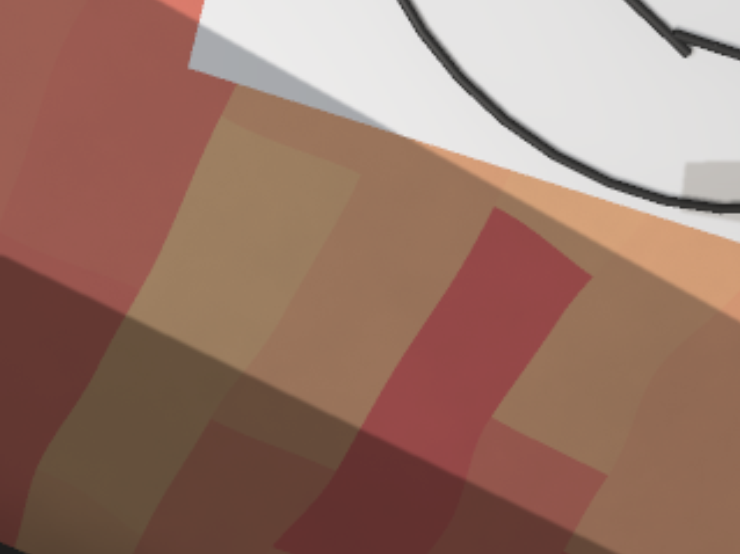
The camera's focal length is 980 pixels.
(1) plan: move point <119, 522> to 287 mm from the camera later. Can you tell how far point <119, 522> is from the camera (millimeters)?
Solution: approx. 422 mm
